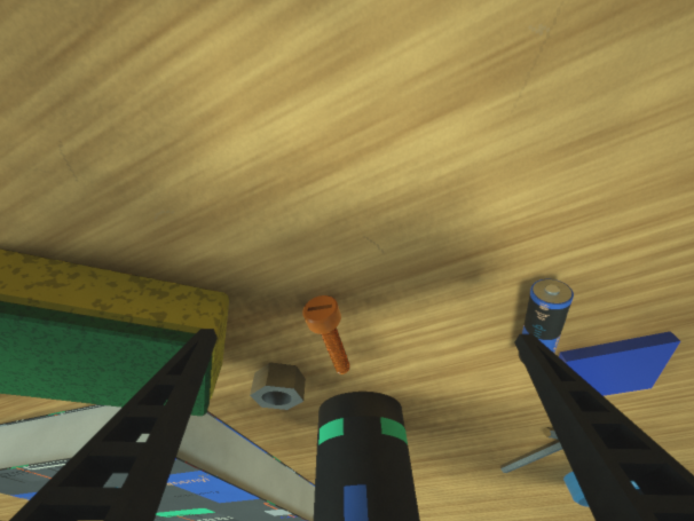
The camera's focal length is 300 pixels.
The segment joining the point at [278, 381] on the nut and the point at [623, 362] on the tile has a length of 7.2 inches.
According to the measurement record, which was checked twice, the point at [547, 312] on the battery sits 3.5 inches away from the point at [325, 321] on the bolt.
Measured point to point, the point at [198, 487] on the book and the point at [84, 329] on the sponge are 6.9 inches apart.
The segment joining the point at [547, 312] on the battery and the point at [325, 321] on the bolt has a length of 3.5 inches.
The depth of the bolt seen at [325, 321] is 4.7 inches.
